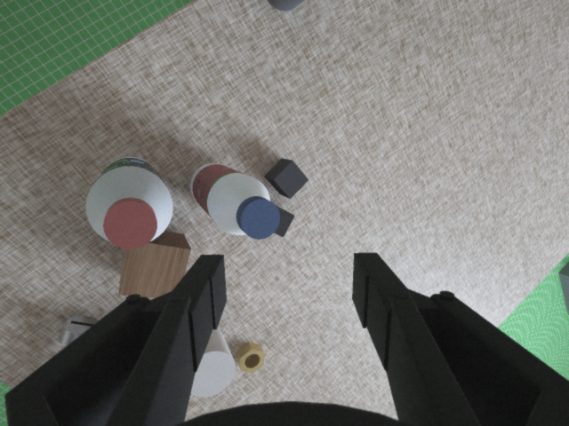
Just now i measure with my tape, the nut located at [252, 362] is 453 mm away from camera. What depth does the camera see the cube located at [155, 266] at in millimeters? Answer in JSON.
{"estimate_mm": 325}
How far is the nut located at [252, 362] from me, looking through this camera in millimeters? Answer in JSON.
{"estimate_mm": 453}
